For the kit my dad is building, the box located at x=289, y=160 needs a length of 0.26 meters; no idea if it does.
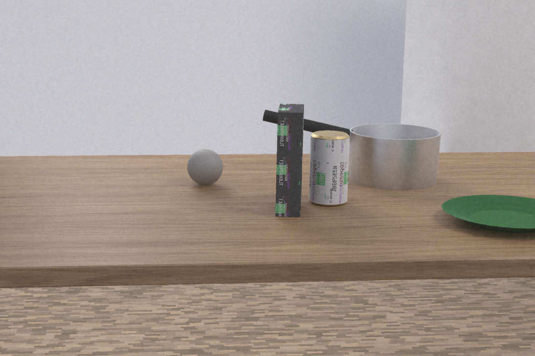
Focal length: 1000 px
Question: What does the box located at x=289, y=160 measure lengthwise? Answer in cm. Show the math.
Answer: Depth: about 163.2 cm
Opposite edges: (287, 217), (291, 104)
Size in pixels = sqrt((291 - 287)^2 + (217 - 104)^2) = 113 px
True size = depth * size in pixels / focal length = 163.2 * 113 / 1000 = 18.4 cm
